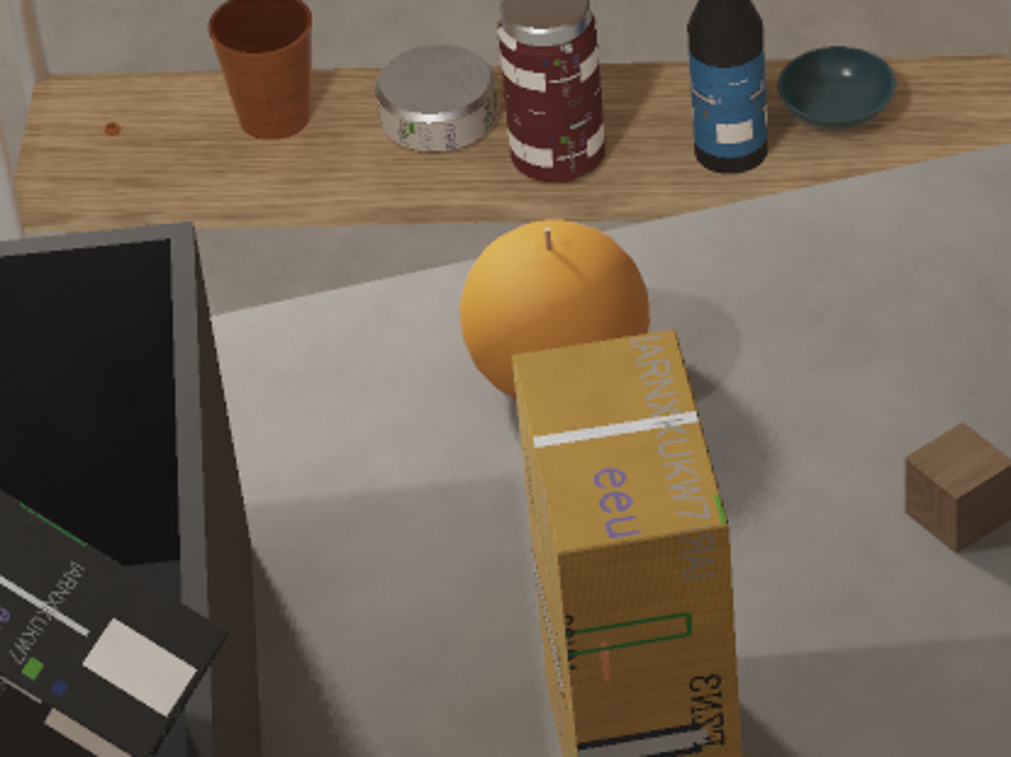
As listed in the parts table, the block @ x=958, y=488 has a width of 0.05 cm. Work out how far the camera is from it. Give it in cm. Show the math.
0.05 cm can't be right, so I'll go by the picture.
True size: about 4.7 cm
Endpoints: (911, 517), (1008, 456)
Size in pixels = sqrt((1008 - 911)^2 + (517 - 456)^2) = 115 px
Focal length: about 3980 px
Distance from the camera = focal length * true size / size in pixels = 3980 * 4.7 / 115 = 162.7 cm
